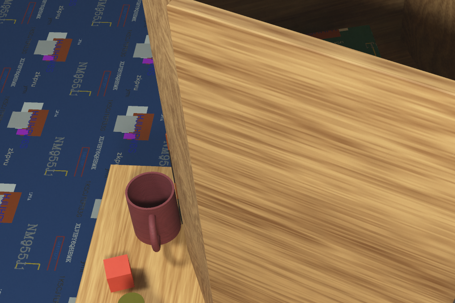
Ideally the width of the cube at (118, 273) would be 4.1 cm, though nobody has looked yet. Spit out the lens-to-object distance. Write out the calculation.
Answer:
True span ≈ 3.4 cm
Endpoints: (106, 276), (131, 270)
Span in the image = sqrt((131 - 106)^2 + (276 - 270)^2) = 26 px
Focal length ≈ 910 px
Distance from the camera = focal length * true span / span in the image = 910 * 3.4 / 26 = 119.0 cm
